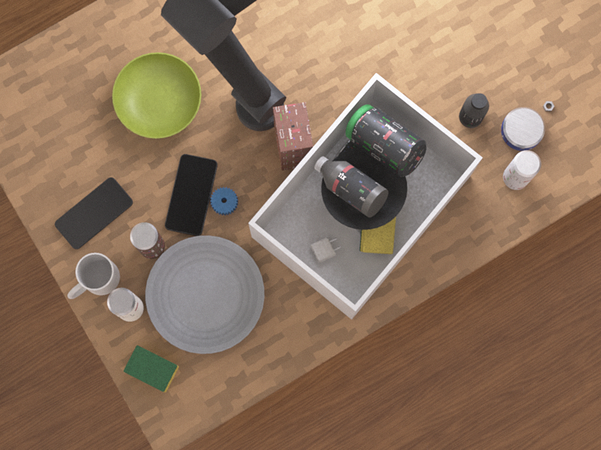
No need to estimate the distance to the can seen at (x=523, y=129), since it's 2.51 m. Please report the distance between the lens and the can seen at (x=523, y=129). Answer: 2.51 m
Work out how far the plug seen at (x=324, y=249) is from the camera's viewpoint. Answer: 2.48 m
